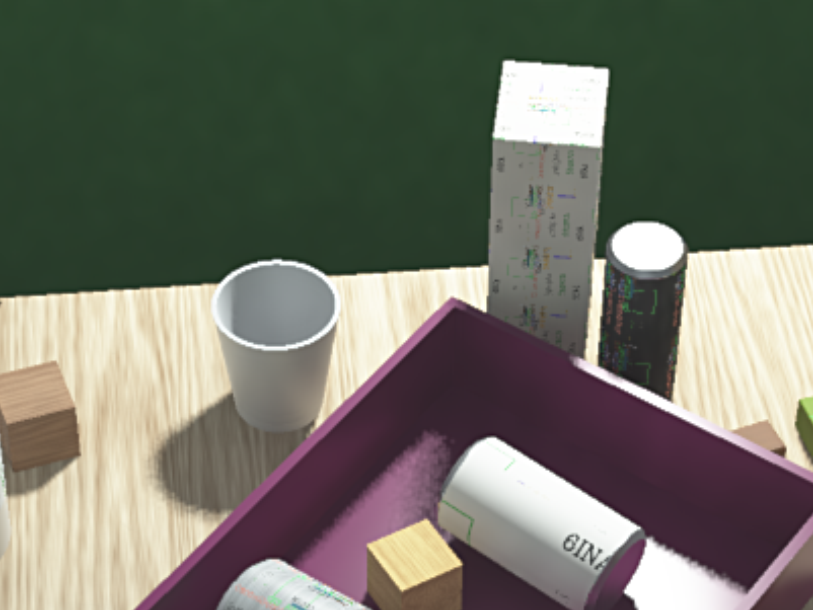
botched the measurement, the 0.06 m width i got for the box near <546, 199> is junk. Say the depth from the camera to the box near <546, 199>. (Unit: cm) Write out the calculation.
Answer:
True size: about 6.8 cm
Edges: (492, 206), (597, 214)
Size in pixels = sqrt((597 - 492)^2 + (214 - 206)^2) = 105 px
Focal length: about 2960 px
Depth = focal length * true size / size in pixels = 2960 * 6.8 / 105 = 191.7 cm
